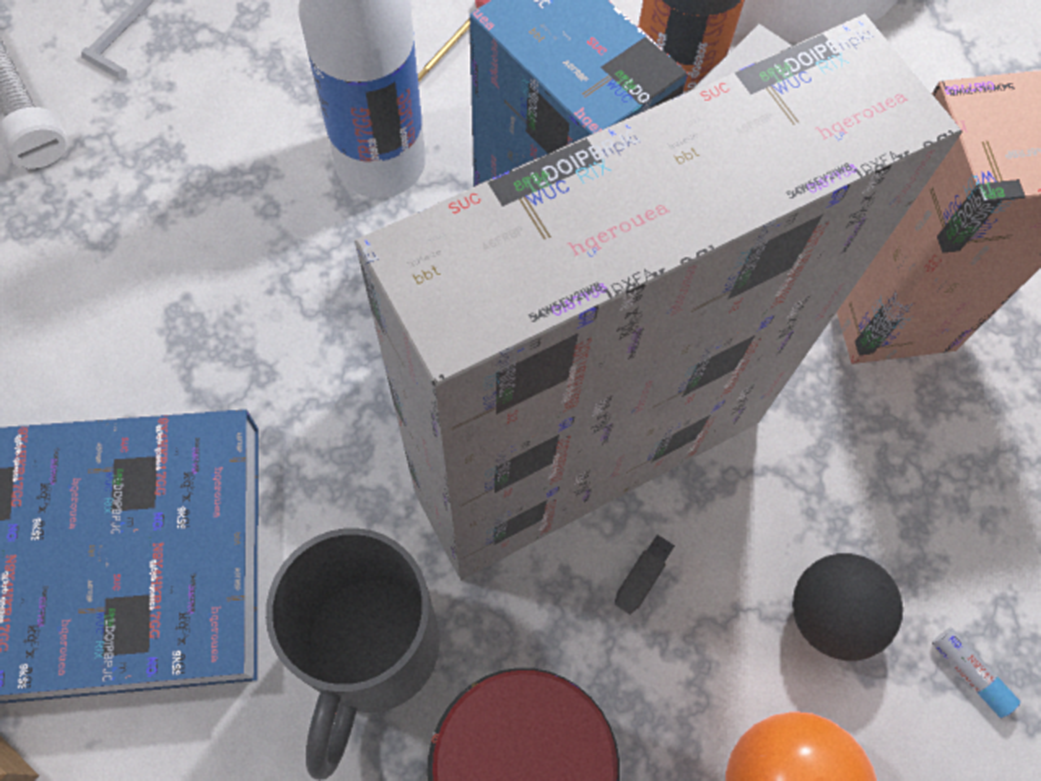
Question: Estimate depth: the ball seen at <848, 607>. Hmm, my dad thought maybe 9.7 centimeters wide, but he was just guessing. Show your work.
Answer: Actual span ≈ 5.4 cm
Opposite edges: (792, 606), (901, 606)
Span in the image = 901 − 792 = 109 px
Focal length ≈ 1020 px
Distance from the camera = focal length × actual span ÷ span in the image = 1020 × 5.4 ÷ 109 = 50.5 cm
